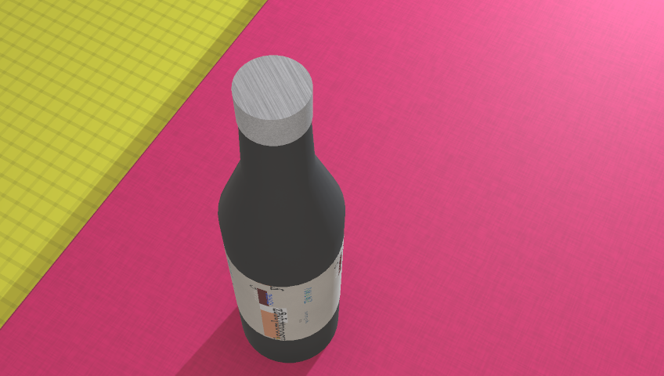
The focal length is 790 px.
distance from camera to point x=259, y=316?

approx. 41.8 centimeters

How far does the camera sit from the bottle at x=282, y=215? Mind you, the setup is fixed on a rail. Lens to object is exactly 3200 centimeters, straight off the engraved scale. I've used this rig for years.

About 33.6 centimeters, going by the photo. Is 3200 centimeters a typo?

